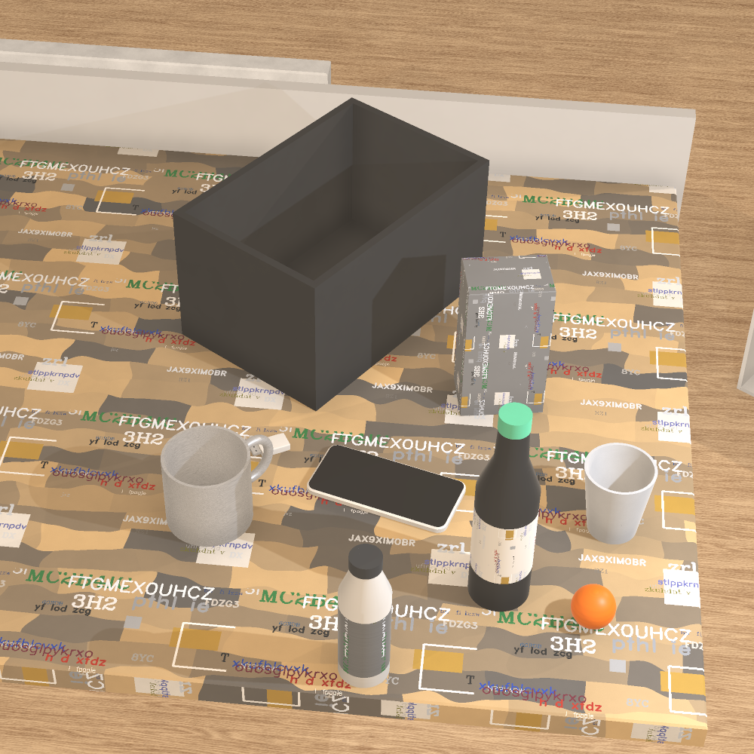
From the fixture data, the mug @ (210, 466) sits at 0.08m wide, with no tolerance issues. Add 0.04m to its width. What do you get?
0.12m.

